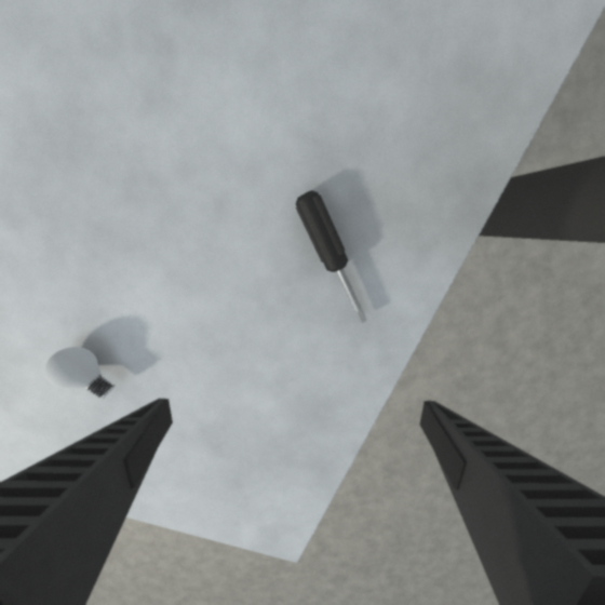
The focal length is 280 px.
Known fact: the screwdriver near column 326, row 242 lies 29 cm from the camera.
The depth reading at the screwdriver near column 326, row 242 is 29 cm.
